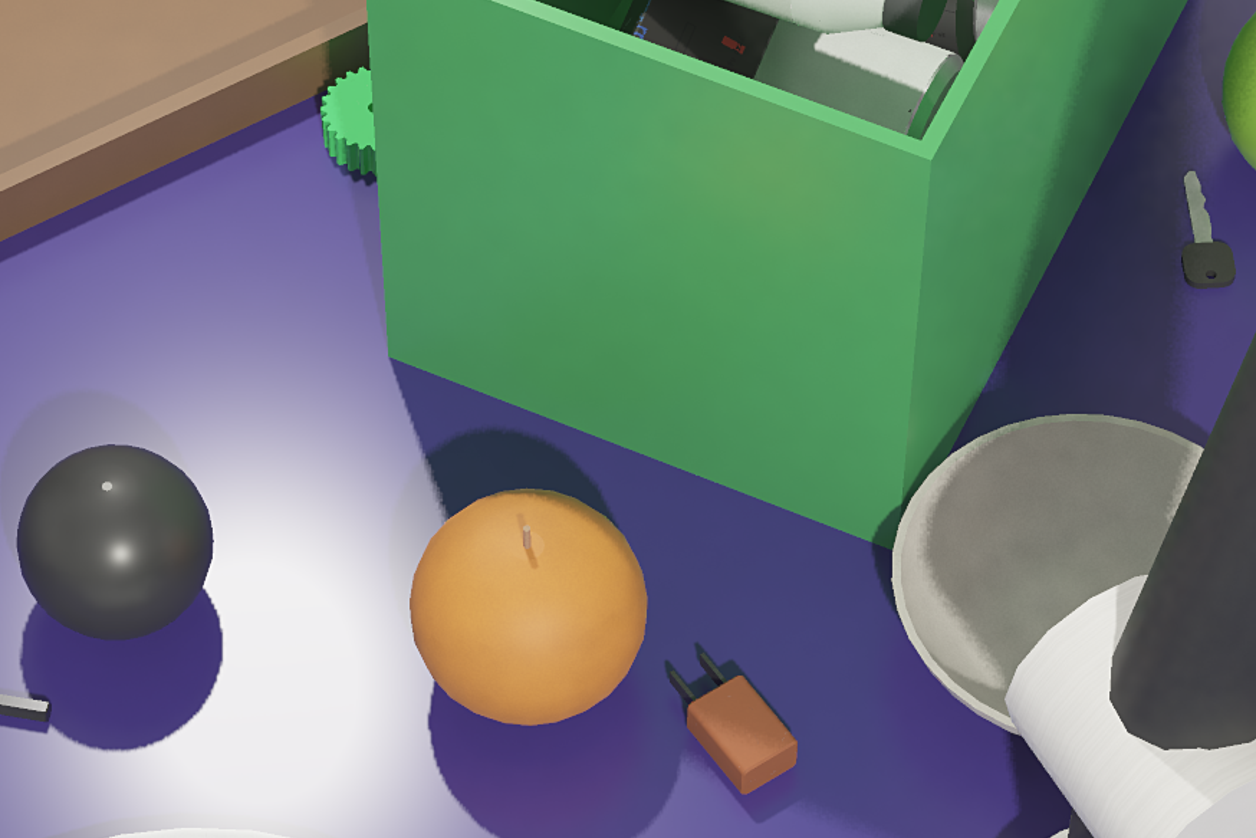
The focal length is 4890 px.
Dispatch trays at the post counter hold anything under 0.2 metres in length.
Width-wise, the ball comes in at 0.07 metres.
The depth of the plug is 1.66 metres.
